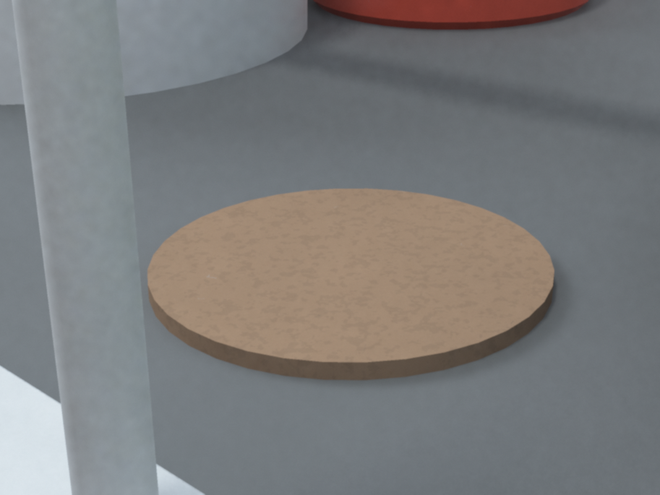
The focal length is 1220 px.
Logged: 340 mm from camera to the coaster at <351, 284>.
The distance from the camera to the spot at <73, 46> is 182 mm.
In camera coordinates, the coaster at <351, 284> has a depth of 340 mm.
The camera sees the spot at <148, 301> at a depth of 343 mm.
